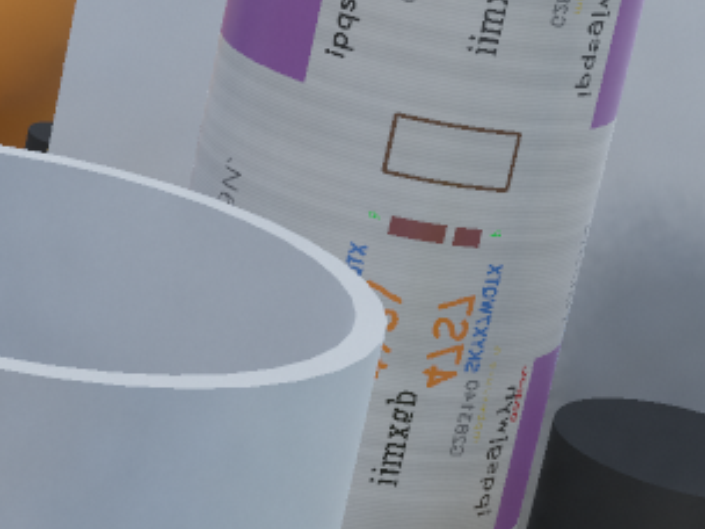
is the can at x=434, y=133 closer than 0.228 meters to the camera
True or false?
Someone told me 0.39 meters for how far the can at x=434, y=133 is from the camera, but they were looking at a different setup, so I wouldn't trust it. false
